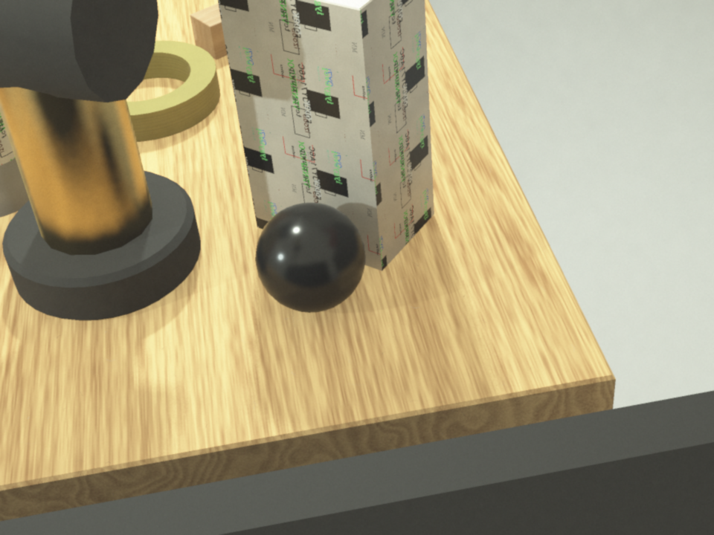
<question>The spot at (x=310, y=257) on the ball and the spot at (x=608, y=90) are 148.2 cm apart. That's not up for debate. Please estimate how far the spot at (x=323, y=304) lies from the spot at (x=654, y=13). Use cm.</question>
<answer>173.4 cm</answer>
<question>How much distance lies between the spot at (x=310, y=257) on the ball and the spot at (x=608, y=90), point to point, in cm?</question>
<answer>148.2 cm</answer>
